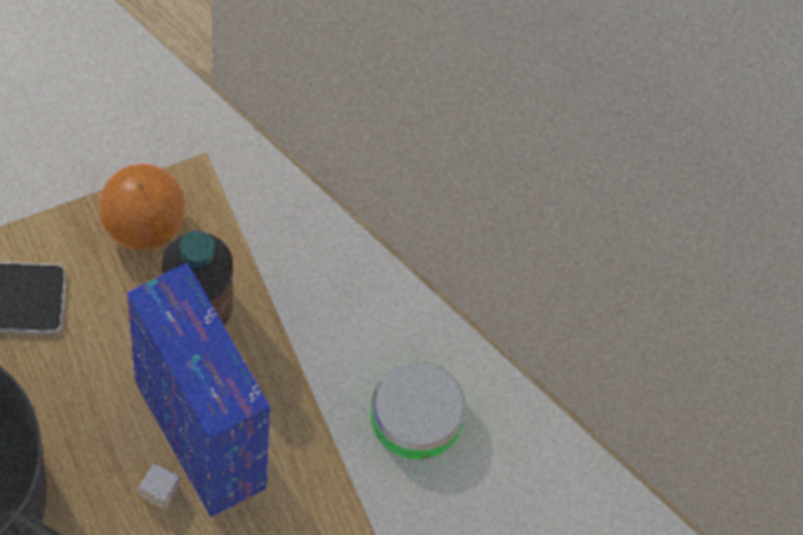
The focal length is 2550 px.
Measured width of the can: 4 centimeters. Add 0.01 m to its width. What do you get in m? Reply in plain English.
Going by the figure you gave, it's 0.05 m.
